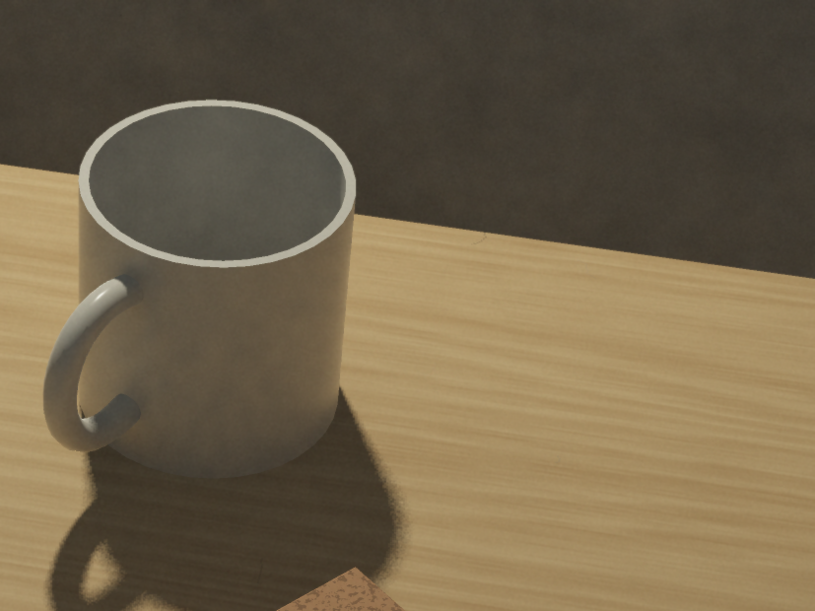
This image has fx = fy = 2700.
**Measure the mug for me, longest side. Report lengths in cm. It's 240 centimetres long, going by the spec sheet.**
I think there's been a mix-up: it looks like 11.6 centimetres, not 240 centimetres.

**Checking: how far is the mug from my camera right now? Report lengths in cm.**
78.5 centimetres.

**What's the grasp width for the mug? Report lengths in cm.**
8.1 centimetres.

